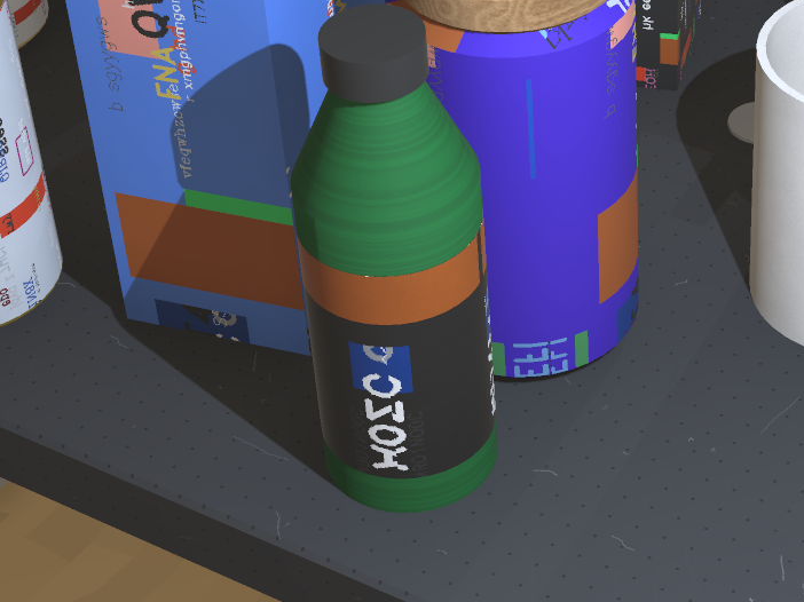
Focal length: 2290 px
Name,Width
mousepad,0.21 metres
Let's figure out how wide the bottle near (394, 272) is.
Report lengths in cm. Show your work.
Distance from the camera ≈ 67.0 cm
Edge pixels: (301, 264), (485, 252)
Apparent size = √((485 − 301)² + (264 − 252)²) = 184 px
Real size = distance from the camera × apparent size ÷ focal length = 67.0 × 184 ÷ 2290 = 5.4 cm
